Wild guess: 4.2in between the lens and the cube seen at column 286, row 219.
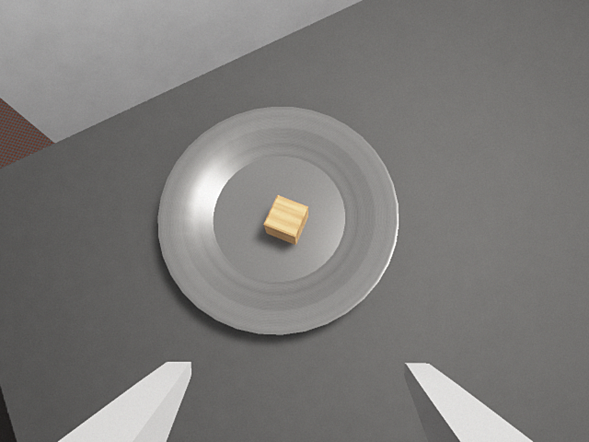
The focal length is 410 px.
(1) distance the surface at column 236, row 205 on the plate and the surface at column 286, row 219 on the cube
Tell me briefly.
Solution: I get 2.5in.
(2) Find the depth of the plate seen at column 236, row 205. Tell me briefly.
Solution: It's 16in away.
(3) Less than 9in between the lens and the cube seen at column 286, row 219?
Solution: no
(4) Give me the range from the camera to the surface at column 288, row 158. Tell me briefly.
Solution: The depth is 16.5in.
